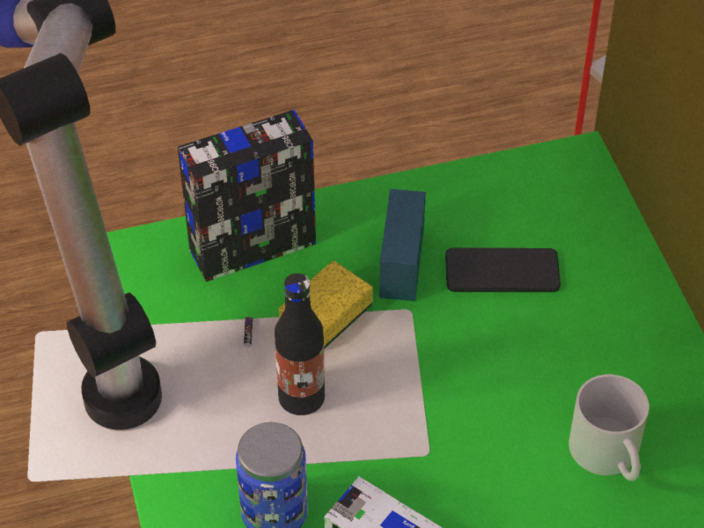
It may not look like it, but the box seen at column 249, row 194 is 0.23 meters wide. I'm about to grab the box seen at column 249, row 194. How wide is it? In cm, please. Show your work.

Real size = 23.0 cm (as stated)
No estimate is needed, so the answer is 23.0 cm.
